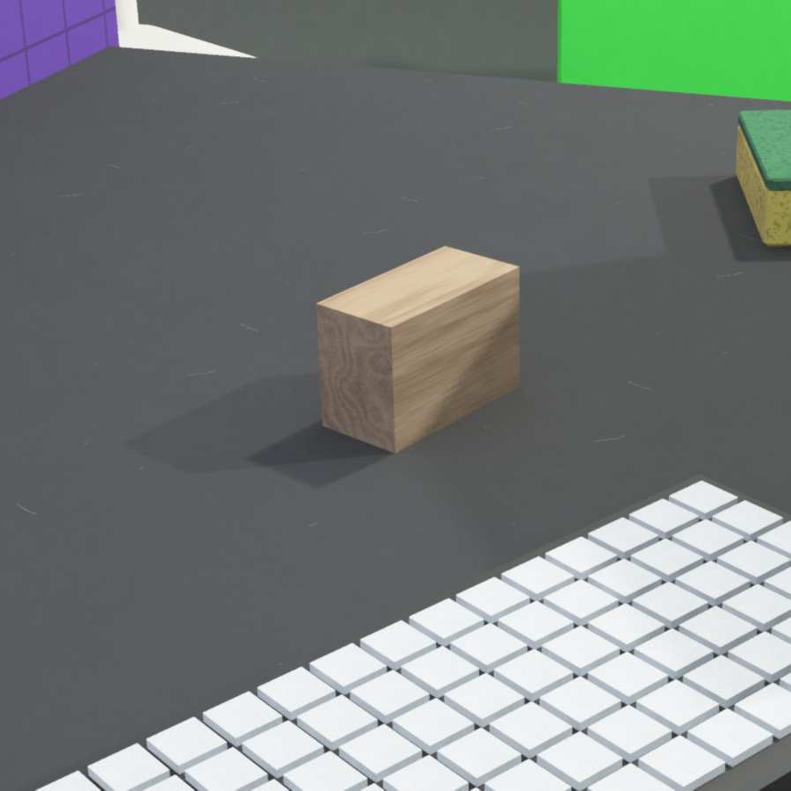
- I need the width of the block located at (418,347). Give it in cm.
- About 8.6 cm
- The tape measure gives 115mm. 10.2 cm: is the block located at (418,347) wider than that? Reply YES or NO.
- YES
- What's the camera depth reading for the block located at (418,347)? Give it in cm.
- About 93.9 cm
